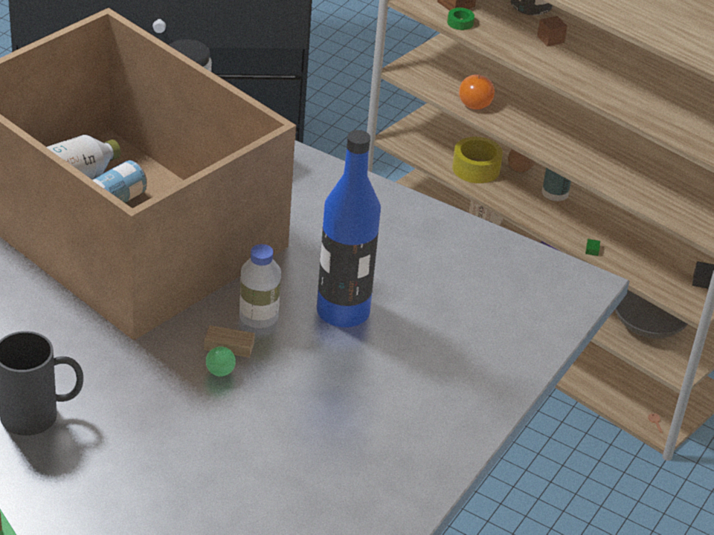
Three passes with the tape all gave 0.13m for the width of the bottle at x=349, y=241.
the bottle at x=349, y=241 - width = 0.13m
